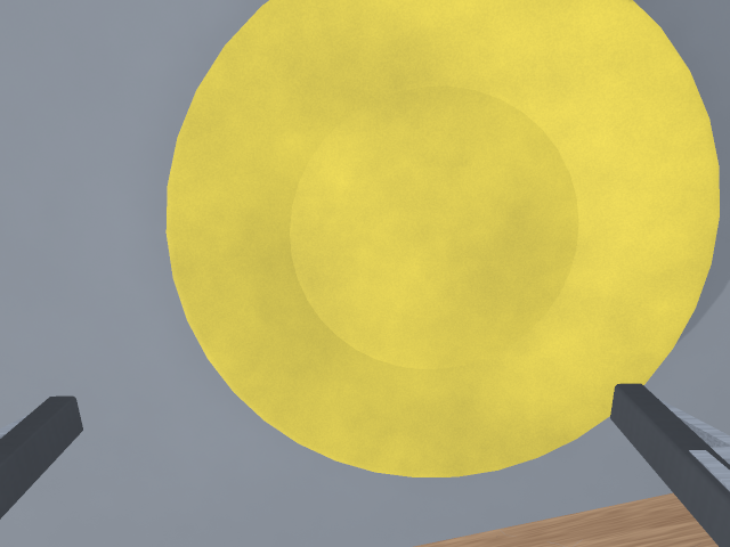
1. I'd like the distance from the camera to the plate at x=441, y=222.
Measured from the camera, the plate at x=441, y=222 is 8.4 in away.
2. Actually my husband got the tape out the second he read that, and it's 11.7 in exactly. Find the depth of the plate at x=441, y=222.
In camera coordinates, the plate at x=441, y=222 has a depth of 11.7 in.
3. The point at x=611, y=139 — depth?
Measured from the camera, the point at x=611, y=139 is 10.7 in away.
